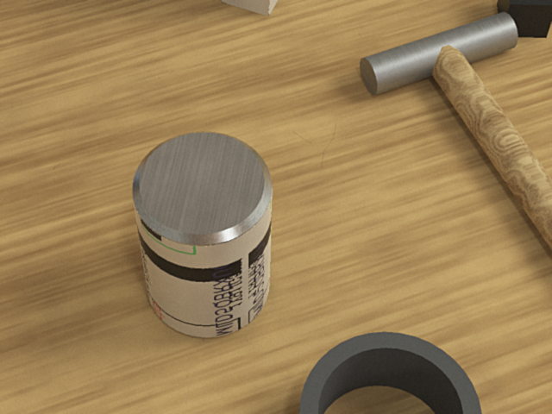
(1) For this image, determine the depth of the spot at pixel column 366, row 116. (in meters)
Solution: Around 0.748 m.
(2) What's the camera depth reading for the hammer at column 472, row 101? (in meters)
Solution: The camera is 0.727 m from the hammer at column 472, row 101.
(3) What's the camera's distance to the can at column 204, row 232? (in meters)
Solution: Somewhere near 0.562 m.
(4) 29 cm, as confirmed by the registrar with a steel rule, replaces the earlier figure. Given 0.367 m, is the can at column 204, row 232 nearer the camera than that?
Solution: yep
